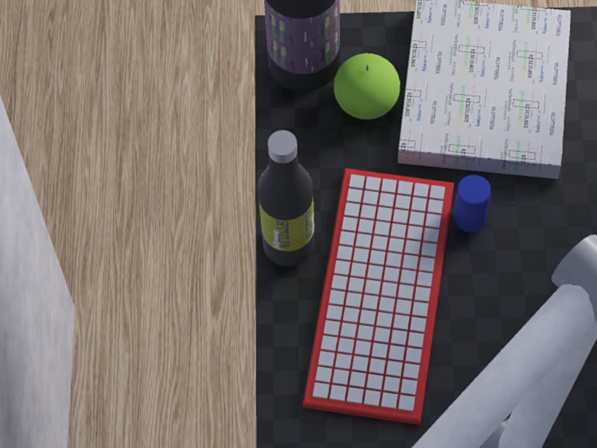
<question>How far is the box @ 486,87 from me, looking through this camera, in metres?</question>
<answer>1.94 meters</answer>
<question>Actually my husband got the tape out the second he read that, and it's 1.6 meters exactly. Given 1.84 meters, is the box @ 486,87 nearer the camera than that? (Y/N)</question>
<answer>Y</answer>
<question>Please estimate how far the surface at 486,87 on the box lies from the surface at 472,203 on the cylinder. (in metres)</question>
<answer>0.15 meters</answer>
